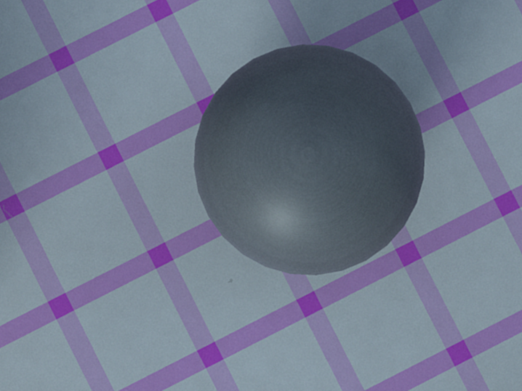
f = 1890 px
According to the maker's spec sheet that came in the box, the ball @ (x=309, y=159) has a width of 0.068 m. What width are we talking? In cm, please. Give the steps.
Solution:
Physical size ≈ 6.8 cm (from the question)
There's nothing to calculate: the width is 6.8 cm.
